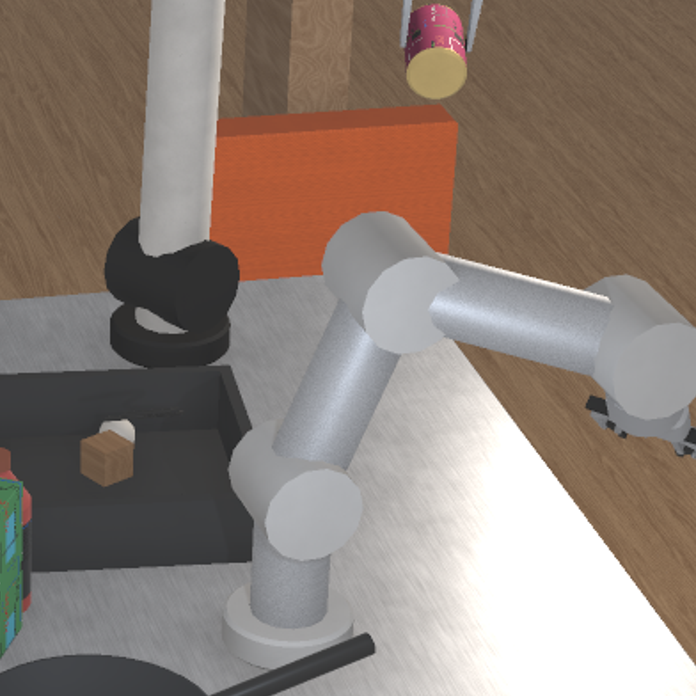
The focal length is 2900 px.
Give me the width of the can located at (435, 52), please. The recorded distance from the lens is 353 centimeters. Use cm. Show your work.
Distance ≈ 353.0 cm (as stated)
Edges: (405, 51), (464, 51)
Apparent span = 464 - 405 = 59 px
True span = distance · apparent span / focal length = 353.0 · 59 / 2900 = 7.2 cm
